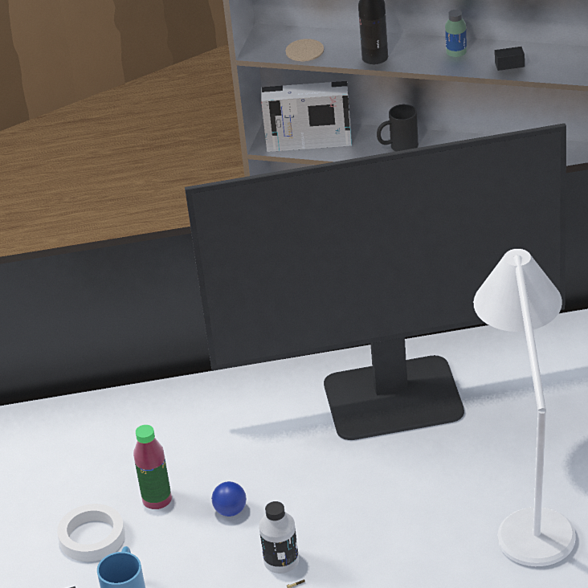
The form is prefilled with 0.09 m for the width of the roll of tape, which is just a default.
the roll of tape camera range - 3.27 m
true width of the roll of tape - 0.11 m
